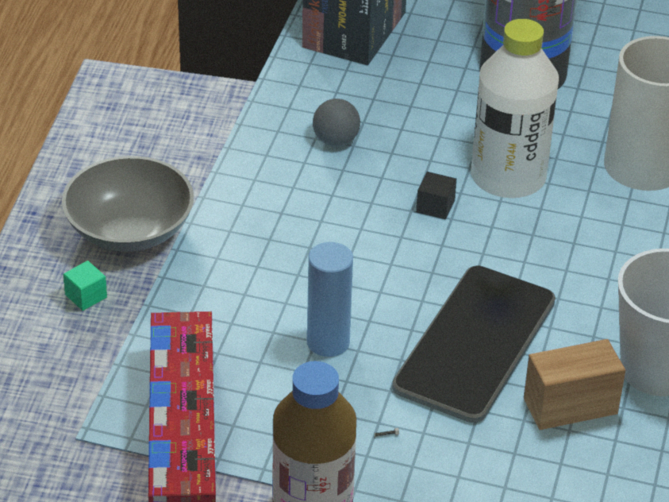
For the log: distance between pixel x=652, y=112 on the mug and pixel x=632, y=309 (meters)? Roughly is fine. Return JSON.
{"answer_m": 0.2}

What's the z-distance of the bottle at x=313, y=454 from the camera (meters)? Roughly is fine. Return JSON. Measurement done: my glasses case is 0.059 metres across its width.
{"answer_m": 1.3}

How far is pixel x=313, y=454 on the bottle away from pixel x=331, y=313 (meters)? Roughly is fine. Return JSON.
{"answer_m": 0.2}

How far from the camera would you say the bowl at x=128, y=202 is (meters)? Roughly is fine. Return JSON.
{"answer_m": 1.6}

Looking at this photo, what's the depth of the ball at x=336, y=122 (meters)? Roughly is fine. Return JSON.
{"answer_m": 1.6}

